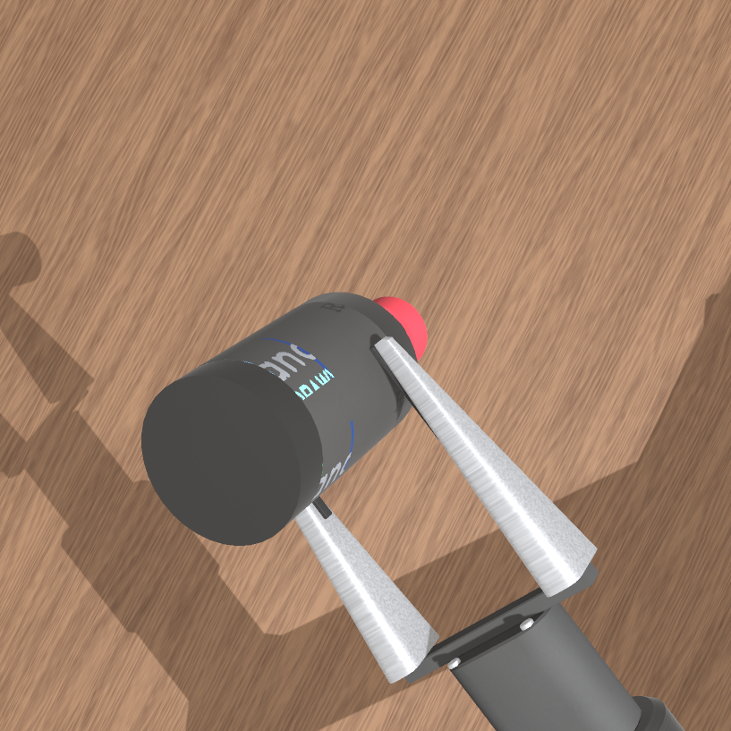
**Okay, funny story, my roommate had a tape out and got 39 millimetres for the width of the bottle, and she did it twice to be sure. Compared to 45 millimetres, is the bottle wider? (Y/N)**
N

